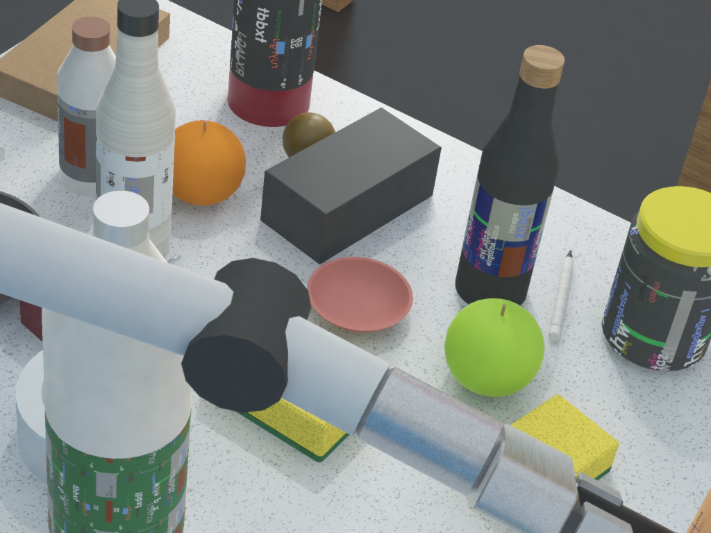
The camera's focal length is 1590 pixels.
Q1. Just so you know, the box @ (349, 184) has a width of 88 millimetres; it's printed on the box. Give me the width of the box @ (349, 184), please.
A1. 88 millimetres

